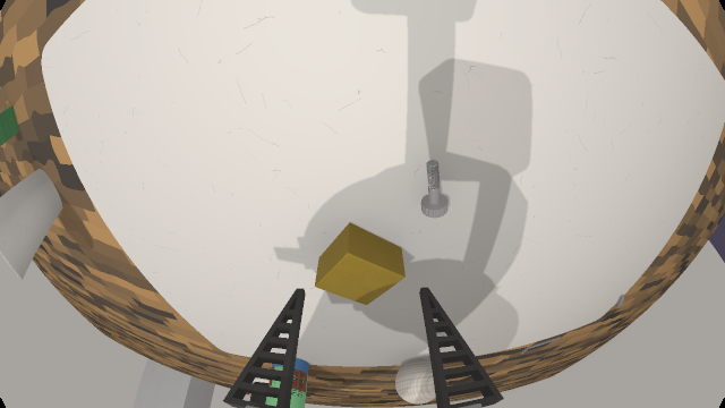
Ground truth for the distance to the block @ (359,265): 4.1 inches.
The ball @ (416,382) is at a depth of 8 inches.
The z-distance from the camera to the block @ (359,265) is 4.1 inches.
